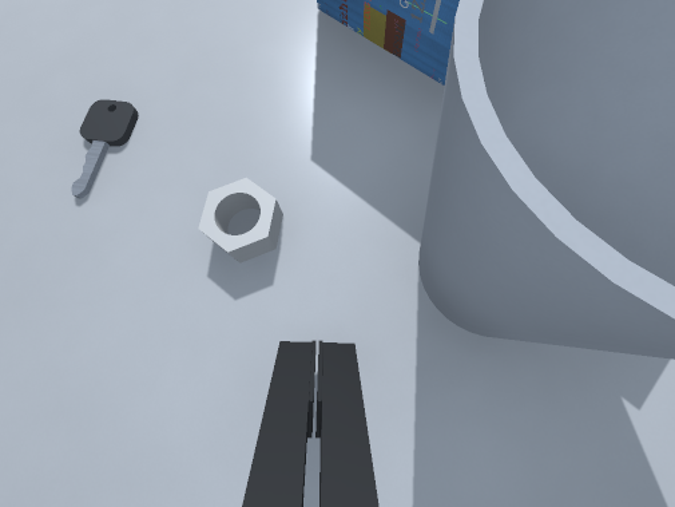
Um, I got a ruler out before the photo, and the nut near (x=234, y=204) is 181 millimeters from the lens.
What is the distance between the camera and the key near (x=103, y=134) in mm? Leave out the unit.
204

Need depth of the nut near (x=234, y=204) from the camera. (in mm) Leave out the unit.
181

